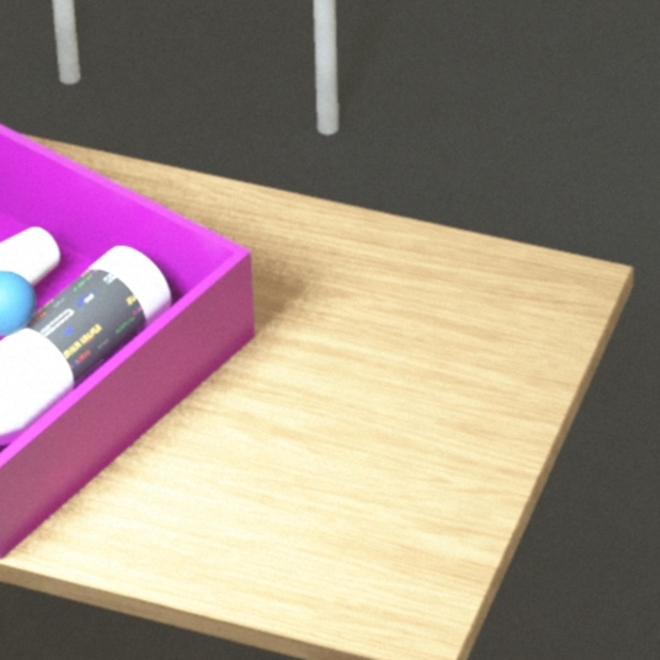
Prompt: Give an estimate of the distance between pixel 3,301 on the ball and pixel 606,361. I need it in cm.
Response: 120 centimeters

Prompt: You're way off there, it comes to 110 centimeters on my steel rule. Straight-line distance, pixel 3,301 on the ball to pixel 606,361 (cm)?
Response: 110 centimeters

